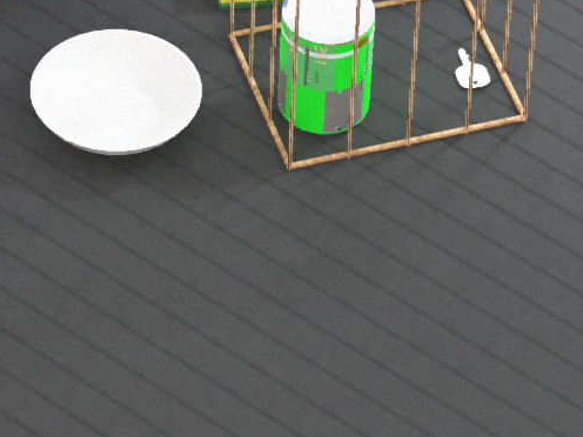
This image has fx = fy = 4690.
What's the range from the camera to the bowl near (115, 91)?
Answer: 3.8 meters
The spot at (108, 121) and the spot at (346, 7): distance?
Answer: 0.22 meters
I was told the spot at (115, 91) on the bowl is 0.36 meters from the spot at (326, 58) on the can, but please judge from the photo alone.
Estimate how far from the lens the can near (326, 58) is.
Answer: 3.71 meters
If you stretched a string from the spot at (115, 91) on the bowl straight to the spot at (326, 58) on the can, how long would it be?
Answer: 0.19 meters
